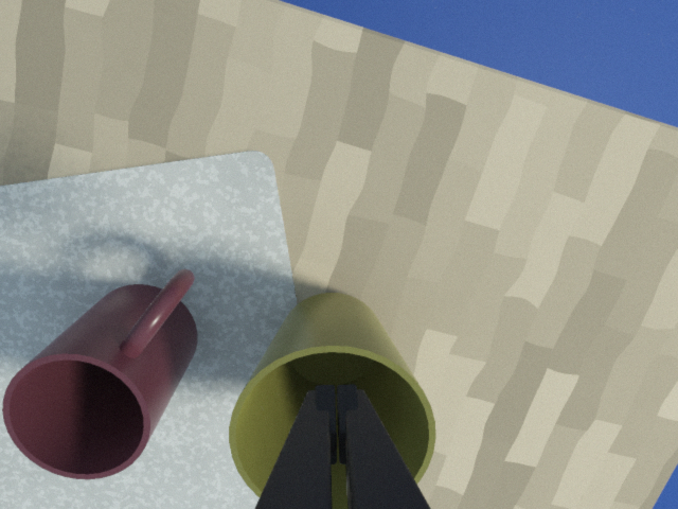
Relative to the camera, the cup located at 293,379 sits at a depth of 311 mm.
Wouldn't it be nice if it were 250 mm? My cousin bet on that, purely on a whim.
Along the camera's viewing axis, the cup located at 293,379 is 311 mm out.
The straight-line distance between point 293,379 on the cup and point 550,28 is 904 mm.
